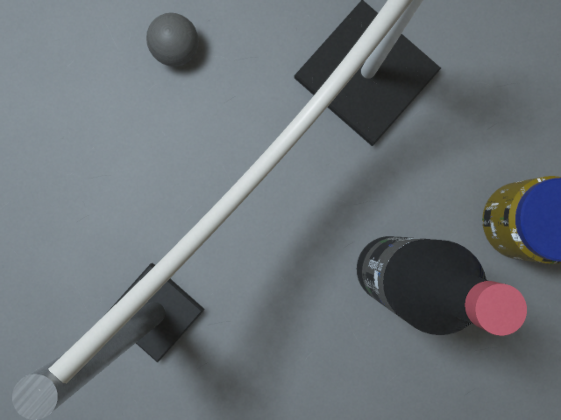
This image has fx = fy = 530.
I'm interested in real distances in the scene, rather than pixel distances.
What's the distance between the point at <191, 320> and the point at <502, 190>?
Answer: about 37.4 centimeters
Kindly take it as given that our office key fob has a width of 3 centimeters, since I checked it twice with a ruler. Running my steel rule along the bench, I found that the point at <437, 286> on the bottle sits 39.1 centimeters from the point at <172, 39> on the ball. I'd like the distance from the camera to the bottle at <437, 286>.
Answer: about 39.2 centimeters
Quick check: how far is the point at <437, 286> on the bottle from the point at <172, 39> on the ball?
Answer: 39.1 centimeters
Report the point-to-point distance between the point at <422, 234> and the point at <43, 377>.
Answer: about 45.5 centimeters
